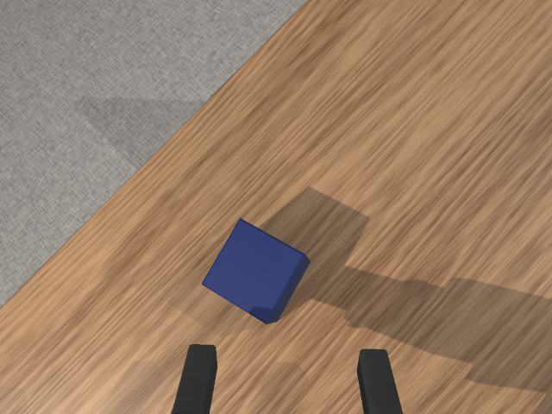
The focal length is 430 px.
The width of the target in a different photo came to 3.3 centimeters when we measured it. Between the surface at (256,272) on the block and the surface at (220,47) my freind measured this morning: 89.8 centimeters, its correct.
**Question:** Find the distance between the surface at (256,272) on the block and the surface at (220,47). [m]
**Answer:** 0.898 m, as you mentioned.

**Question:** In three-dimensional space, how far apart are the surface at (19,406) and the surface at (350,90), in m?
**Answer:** It comes to 0.158 m.

